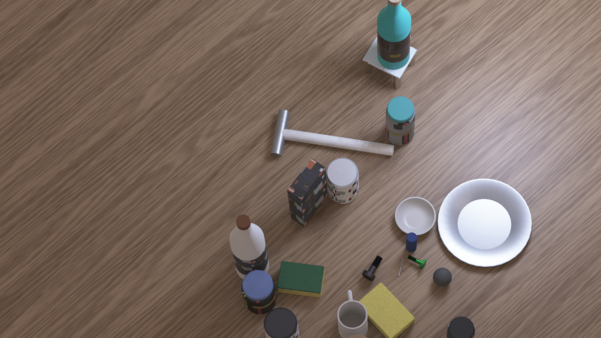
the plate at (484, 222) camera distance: 4.14 meters
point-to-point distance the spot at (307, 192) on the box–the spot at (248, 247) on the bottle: 0.19 meters
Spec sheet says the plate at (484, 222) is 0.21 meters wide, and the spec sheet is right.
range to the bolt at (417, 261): 4.06 meters
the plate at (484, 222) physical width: 0.21 meters
